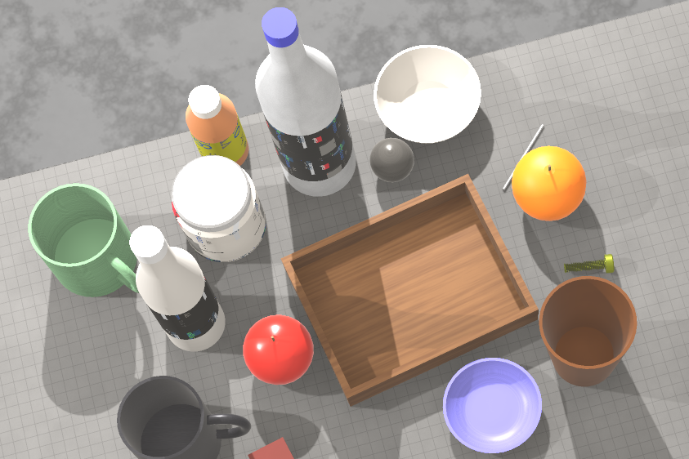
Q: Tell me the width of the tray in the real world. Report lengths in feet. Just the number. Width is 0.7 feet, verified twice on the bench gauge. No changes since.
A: 0.7
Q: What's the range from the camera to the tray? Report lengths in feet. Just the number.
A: 5.9
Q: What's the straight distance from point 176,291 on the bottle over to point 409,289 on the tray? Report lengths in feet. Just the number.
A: 0.9
